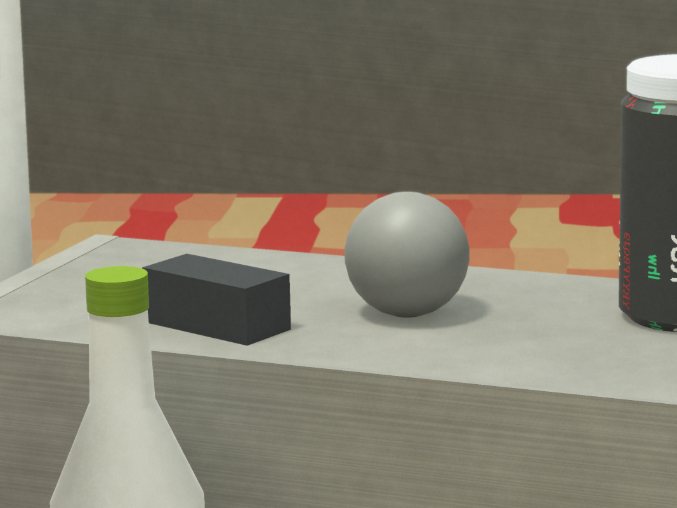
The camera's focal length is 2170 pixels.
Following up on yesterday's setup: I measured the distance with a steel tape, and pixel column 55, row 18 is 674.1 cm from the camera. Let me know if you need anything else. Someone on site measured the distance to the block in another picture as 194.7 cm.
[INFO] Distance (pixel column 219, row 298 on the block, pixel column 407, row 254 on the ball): 12.8 cm
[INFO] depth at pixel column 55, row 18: 674.1 cm
